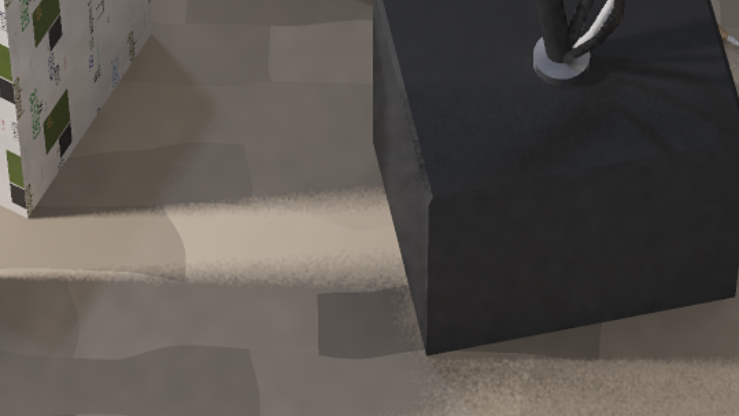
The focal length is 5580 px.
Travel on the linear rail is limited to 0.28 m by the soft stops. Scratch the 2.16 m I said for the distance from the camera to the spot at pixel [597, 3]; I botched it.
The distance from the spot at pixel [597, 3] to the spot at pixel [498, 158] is 0.08 m.
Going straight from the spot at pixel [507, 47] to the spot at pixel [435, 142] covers 0.05 m.
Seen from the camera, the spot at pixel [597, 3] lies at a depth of 2.07 m.
